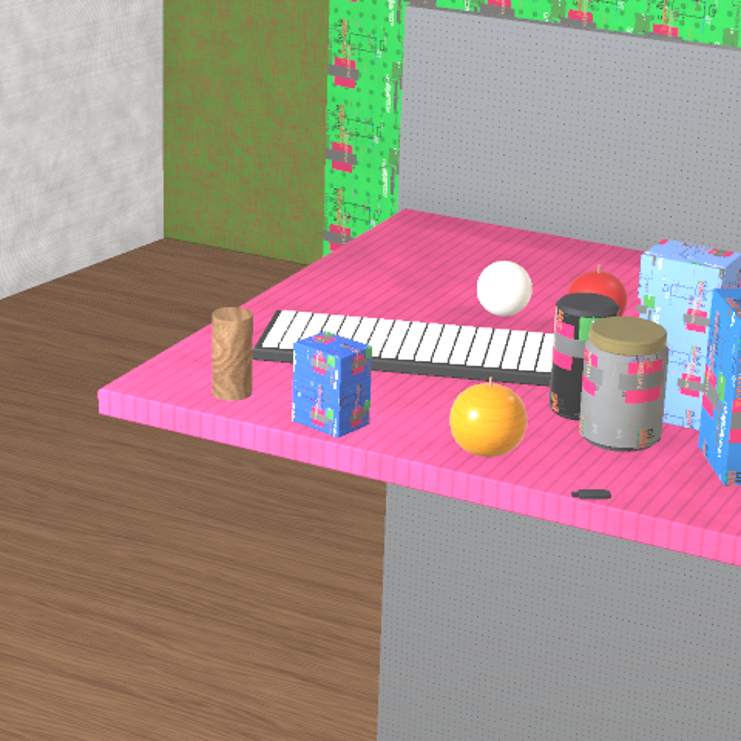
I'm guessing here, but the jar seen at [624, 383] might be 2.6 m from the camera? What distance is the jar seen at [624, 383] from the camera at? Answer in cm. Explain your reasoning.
Physical span ≈ 13.6 cm
Opposite edges: (619, 451), (629, 317)
Span in pixels = √((629 - 619)² + (451 - 317)²) = 134 px
Focal length ≈ 2190 px
Depth = focal length · physical span / span in pixels = 2190 · 13.6 / 134 = 222.3 cm
